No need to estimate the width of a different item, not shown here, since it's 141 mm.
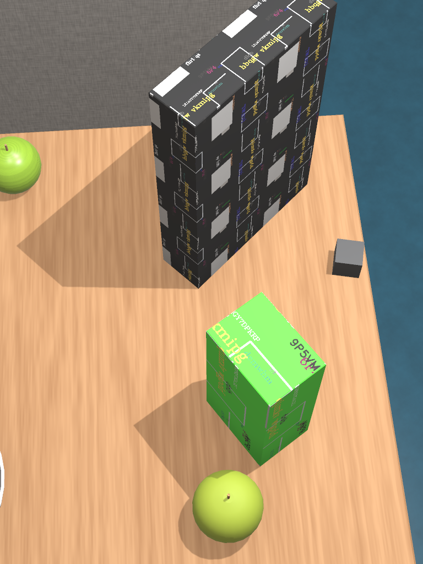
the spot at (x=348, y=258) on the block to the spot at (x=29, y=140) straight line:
407 mm.
